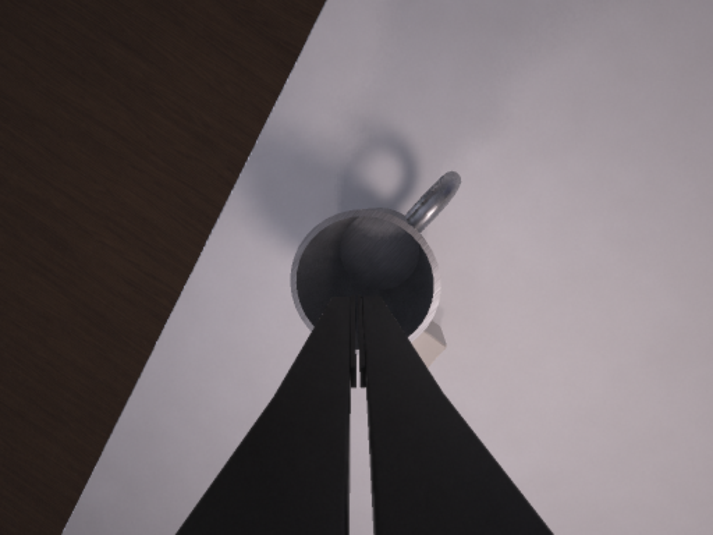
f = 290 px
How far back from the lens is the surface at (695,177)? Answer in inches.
7.9 in.
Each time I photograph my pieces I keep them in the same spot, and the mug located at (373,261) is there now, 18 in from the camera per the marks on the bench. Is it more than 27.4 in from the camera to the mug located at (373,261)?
No.
